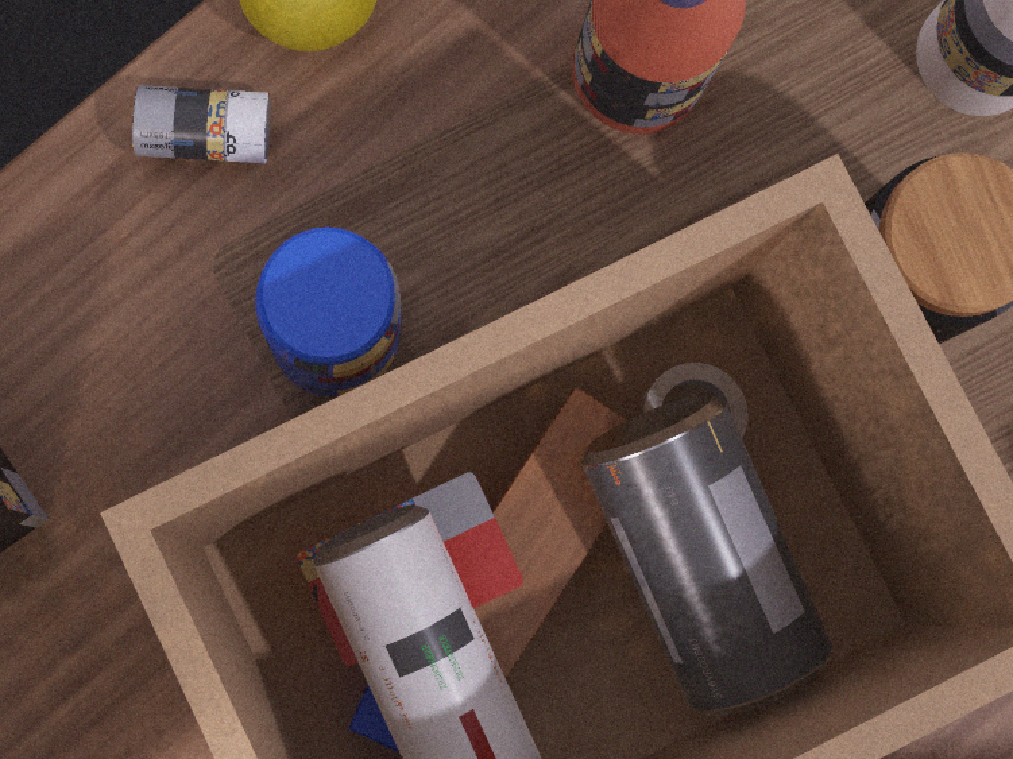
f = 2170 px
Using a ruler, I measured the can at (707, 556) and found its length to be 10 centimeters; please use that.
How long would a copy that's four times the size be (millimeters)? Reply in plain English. That would be 400 millimeters.
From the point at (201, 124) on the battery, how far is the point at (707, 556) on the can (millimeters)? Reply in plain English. It comes to 233 millimeters.
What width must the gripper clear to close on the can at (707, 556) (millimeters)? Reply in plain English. 49 millimeters
